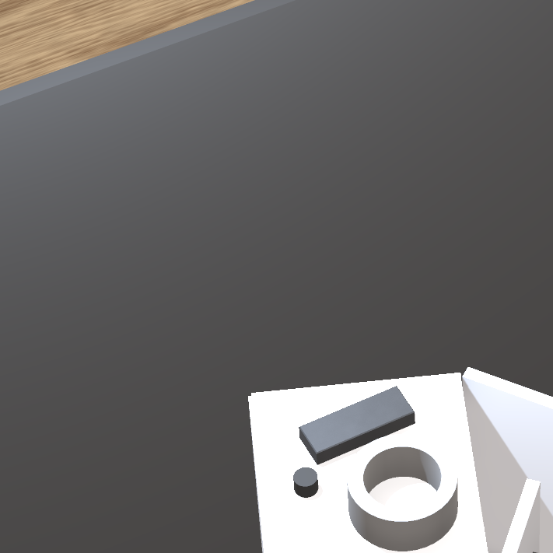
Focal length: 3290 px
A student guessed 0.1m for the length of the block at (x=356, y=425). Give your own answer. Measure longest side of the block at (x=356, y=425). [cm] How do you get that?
Depth ≈ 327.9 cm
Edges: (305, 447), (408, 403)
Span in the image = √((408 - 305)² + (447 - 403)²) = 112 px
Actual span = depth × span in the image / focal length = 327.9 × 112 / 3290 = 11.2 cm
